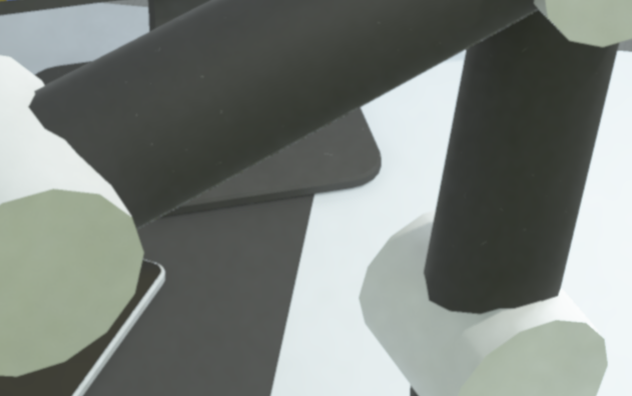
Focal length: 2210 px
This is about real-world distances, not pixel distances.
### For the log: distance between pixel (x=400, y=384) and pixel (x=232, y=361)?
102 millimeters

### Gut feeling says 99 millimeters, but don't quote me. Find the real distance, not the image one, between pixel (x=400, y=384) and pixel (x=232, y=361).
102 millimeters

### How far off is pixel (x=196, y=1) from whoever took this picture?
1440 millimeters

